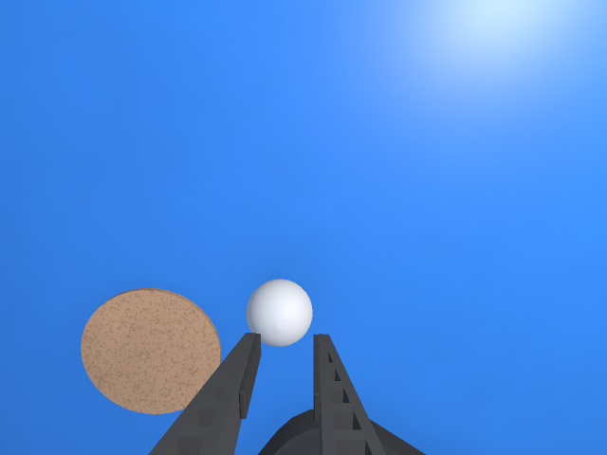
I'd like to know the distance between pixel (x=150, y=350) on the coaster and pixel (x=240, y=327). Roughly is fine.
6 cm

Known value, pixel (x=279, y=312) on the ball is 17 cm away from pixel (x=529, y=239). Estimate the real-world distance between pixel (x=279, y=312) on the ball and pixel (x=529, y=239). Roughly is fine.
17 cm

